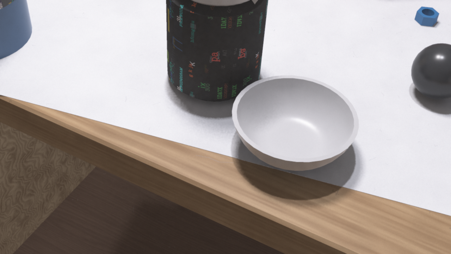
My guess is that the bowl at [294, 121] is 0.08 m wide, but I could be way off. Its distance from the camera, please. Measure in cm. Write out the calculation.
True span ≈ 7.8 cm
Edges: (232, 107), (354, 138)
Span in pixels = √((354 - 232)² + (138 - 107)²) = 126 px
Focal length ≈ 630 px
Distance = focal length × true span / span in pixels = 630 × 7.8 / 126 = 39.0 cm
